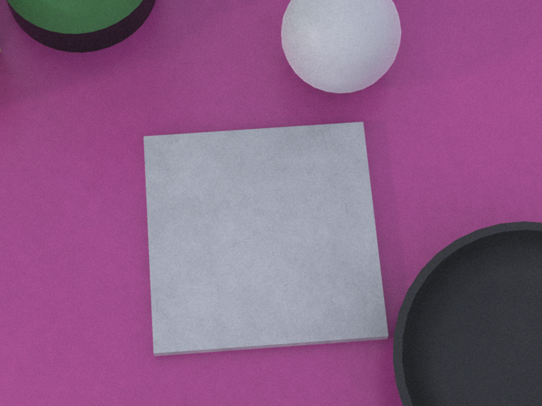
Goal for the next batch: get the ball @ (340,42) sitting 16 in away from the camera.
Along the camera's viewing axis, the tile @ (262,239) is 15.6 in out.
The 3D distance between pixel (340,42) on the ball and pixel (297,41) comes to 0.6 in.
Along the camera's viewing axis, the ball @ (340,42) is 15.2 in out.
